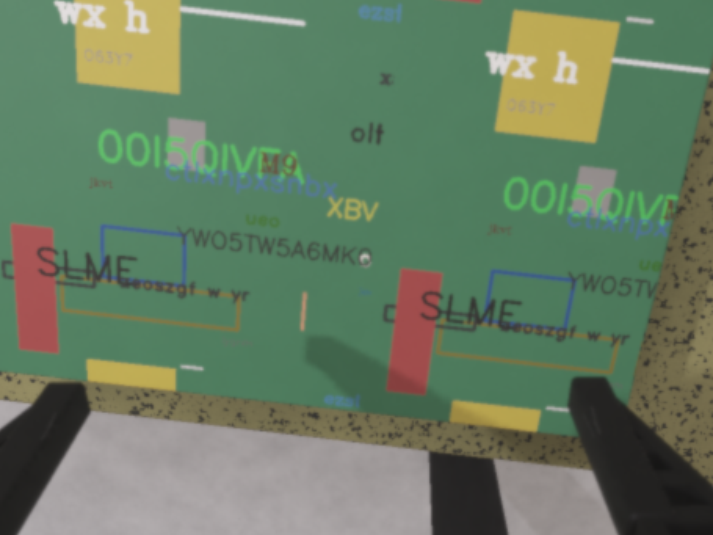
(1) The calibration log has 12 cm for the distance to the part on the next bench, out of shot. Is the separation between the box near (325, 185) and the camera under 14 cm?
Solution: No
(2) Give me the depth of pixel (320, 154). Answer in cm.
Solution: 16.8
